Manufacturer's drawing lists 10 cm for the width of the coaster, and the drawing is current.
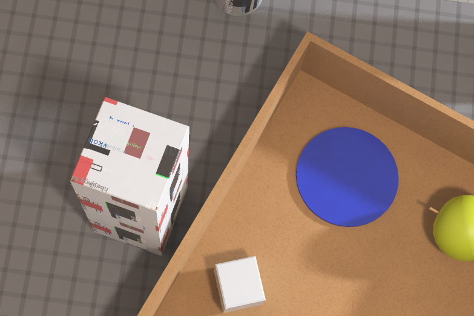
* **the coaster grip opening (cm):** 10
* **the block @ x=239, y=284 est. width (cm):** 4
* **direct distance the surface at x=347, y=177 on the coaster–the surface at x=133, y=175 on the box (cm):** 27
